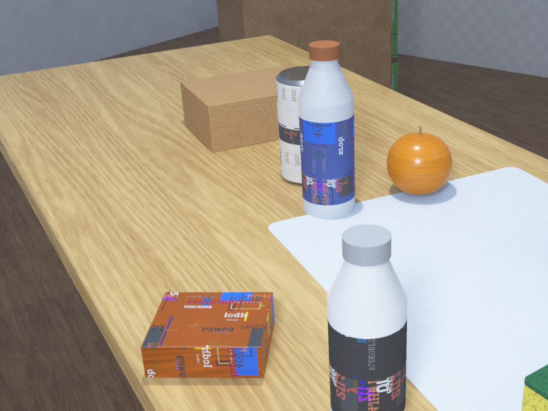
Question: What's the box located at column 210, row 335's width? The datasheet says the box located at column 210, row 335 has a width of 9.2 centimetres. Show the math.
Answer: Actual span = 9.2 cm (given)
Answer: 9.2 cm
